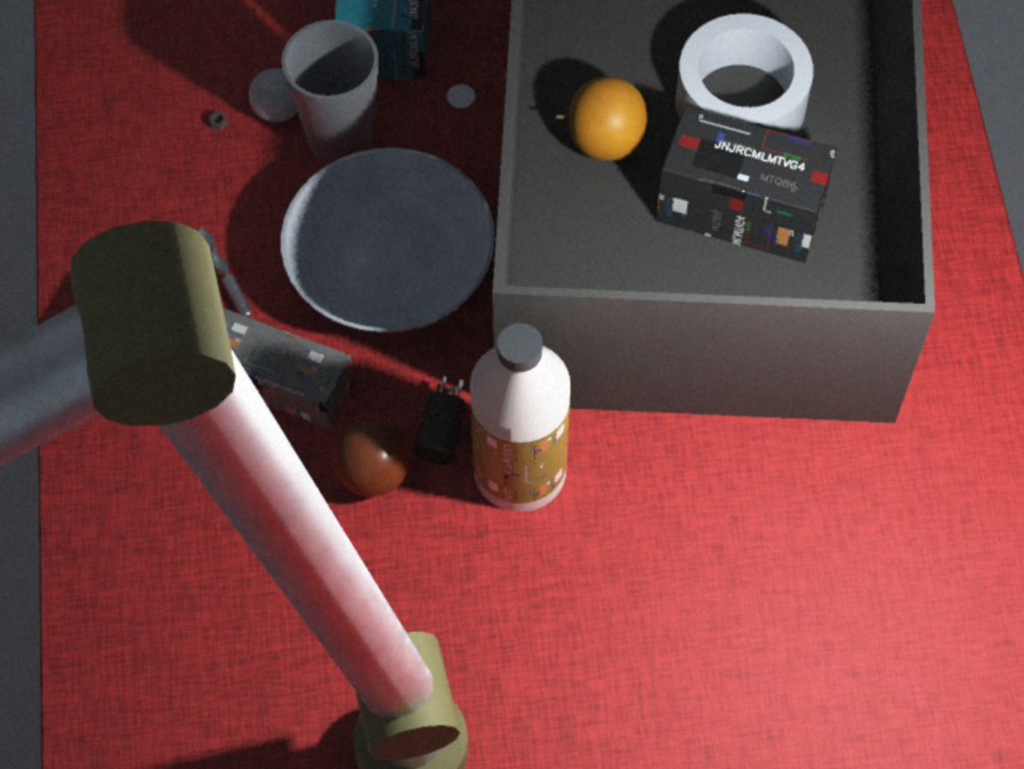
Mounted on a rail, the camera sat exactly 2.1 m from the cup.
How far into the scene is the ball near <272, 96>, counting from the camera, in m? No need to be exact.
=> 2.1 m
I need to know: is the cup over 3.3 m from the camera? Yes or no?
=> no
